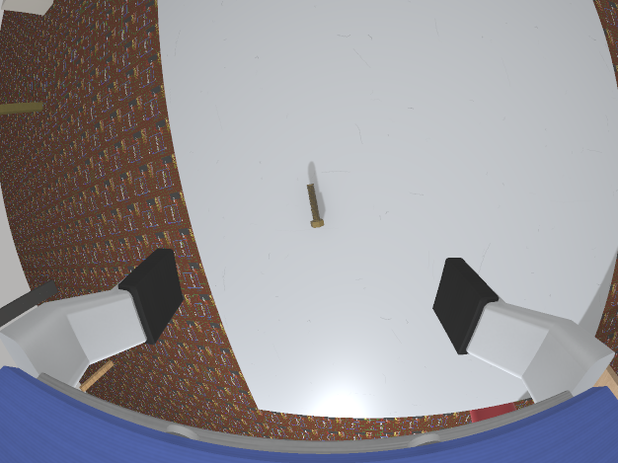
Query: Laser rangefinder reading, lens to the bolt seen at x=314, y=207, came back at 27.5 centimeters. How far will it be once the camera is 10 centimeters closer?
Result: That would be 17.5 centimeters.
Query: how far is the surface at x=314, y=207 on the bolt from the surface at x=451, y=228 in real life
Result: I get 14.1 centimeters.
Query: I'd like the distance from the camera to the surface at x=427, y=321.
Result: Depth: 29.1 centimeters.
